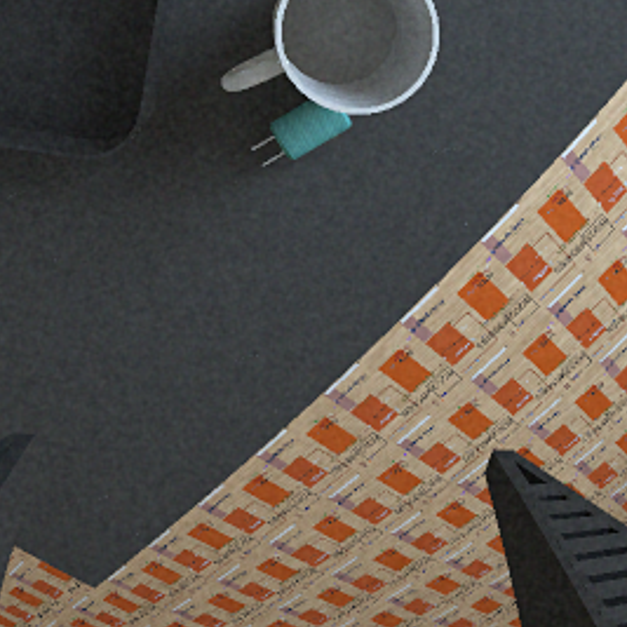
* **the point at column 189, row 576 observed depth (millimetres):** 1964
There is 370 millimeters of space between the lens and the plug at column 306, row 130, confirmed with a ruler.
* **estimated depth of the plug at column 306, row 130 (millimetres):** 370
